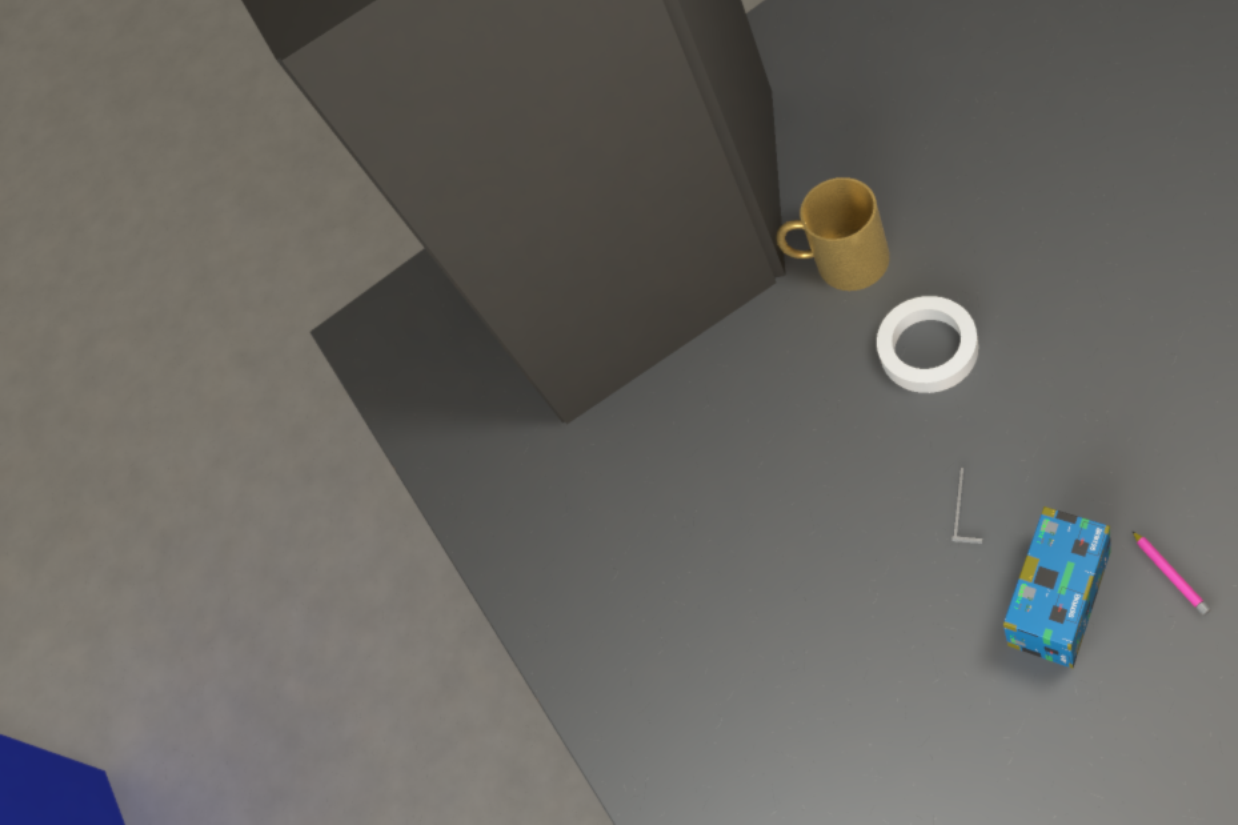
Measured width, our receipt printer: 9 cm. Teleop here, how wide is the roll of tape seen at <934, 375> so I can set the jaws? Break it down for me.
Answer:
Depth ≈ 147.6 cm
Edges: (877, 344), (977, 344)
Apparent span = 977 - 877 = 100 px
Focal length ≈ 1340 px
Actual span = depth · apparent span / focal length = 147.6 · 100 / 1340 = 11.0 cm
